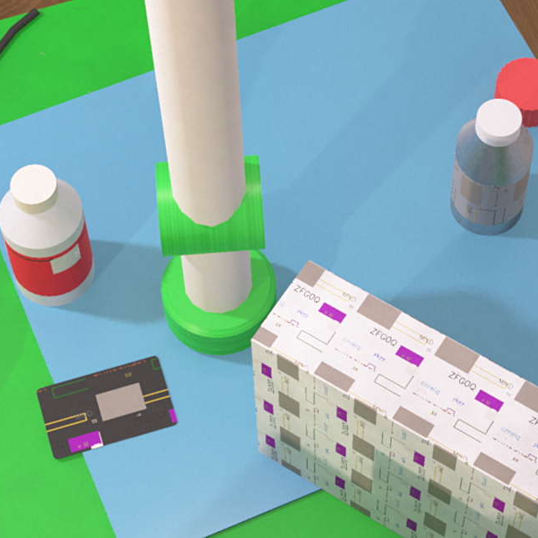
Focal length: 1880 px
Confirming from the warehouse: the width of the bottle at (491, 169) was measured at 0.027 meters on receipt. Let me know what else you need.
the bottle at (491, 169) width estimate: 0.027 meters
